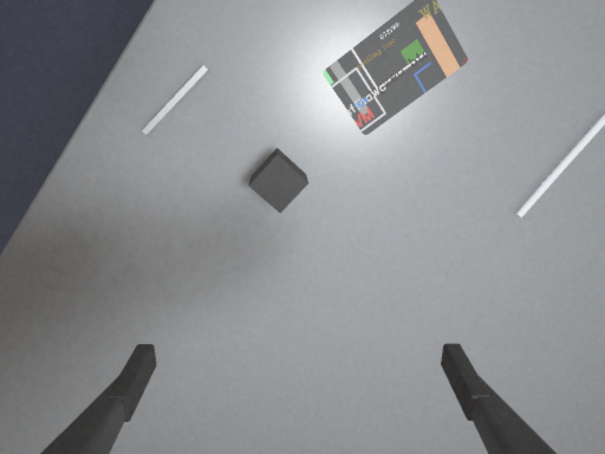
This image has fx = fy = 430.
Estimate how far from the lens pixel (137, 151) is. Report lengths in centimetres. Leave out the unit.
30.5
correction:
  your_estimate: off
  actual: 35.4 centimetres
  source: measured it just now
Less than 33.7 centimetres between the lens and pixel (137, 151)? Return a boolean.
False
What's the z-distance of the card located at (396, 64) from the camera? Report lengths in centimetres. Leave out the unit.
34.2
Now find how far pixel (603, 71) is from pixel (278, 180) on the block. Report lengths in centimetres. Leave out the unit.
27.9
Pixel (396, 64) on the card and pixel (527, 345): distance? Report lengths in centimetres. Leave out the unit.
30.9
